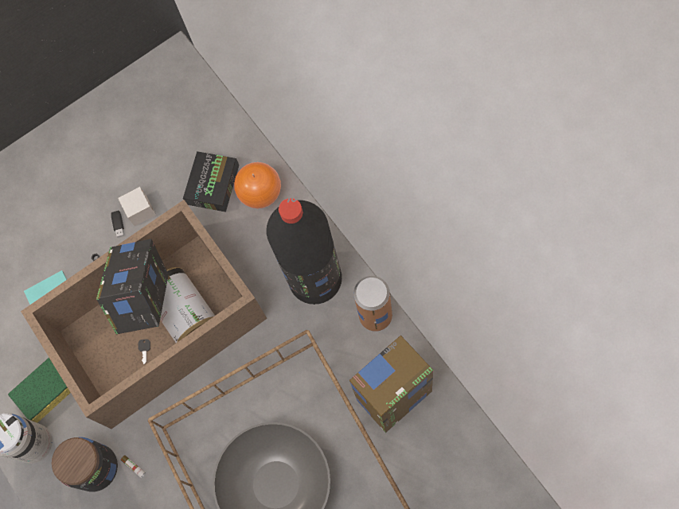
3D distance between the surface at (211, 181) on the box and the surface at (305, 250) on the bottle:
0.3 meters.
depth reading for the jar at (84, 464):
1.4 meters.
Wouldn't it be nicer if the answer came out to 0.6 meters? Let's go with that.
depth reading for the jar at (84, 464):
1.4 meters.
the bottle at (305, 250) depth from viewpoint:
1.3 meters.
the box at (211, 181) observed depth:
1.6 meters.
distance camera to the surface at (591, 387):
2.1 meters.
